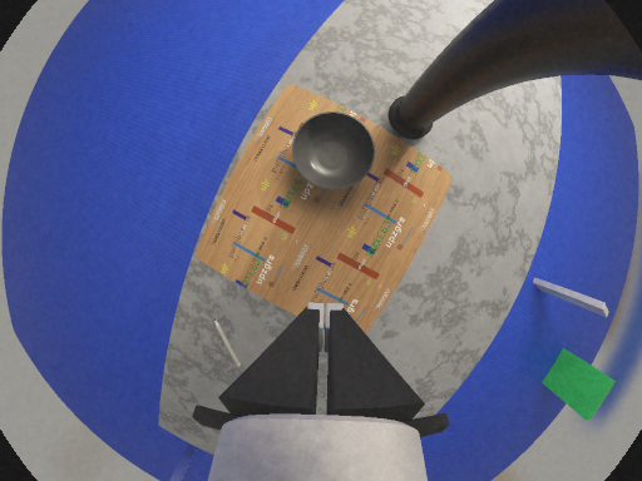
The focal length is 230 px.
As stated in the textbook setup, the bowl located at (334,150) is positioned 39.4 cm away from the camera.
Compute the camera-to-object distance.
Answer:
39.4 cm
